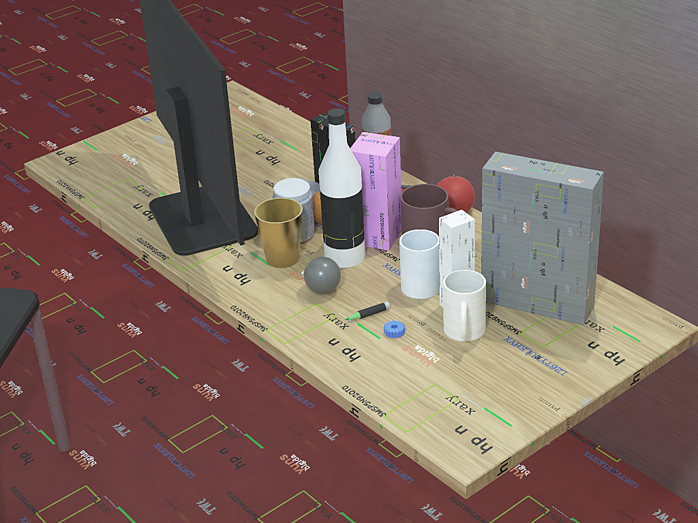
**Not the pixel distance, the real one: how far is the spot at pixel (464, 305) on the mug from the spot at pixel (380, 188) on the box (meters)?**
0.33

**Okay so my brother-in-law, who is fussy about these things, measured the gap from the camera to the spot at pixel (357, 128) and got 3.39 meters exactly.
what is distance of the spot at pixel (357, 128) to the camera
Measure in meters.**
3.39

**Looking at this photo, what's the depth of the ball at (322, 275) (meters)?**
2.3

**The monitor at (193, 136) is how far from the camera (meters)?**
2.43

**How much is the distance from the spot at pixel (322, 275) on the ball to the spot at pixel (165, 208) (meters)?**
0.45

